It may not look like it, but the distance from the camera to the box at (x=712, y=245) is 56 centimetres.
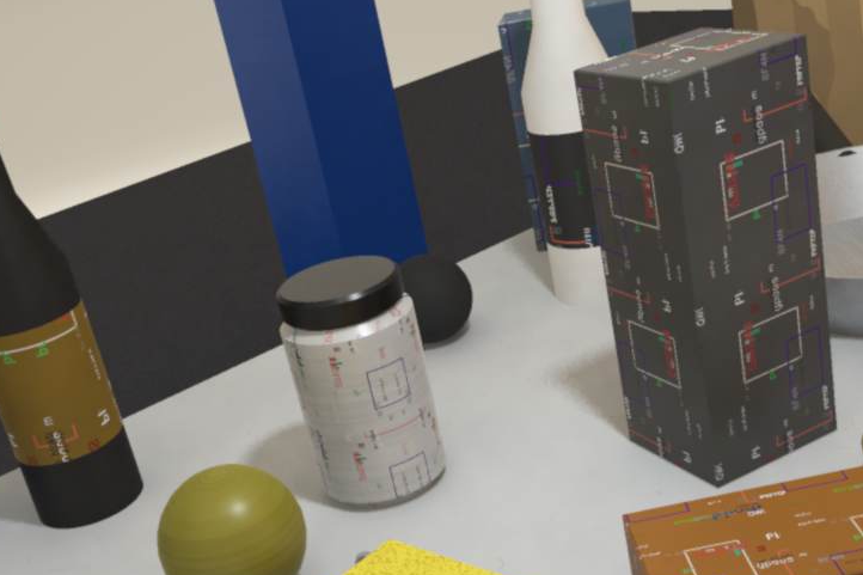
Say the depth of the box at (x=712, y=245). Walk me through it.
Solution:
Distance ≈ 56.0 cm (from the question)
There's nothing to calculate: the depth is 56.0 cm.
